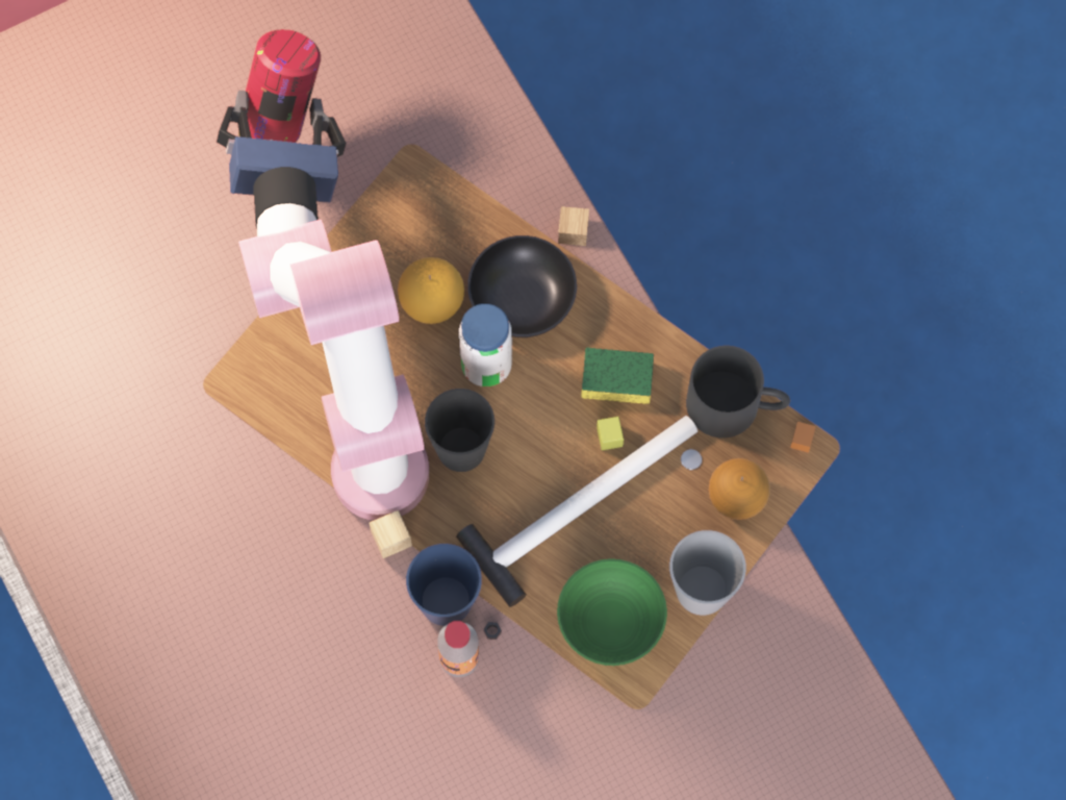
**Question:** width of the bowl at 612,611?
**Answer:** ~0.13 m.

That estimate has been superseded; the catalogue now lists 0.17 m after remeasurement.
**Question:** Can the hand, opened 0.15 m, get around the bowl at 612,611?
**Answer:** No.

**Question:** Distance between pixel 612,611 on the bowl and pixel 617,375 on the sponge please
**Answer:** ~0.38 m.

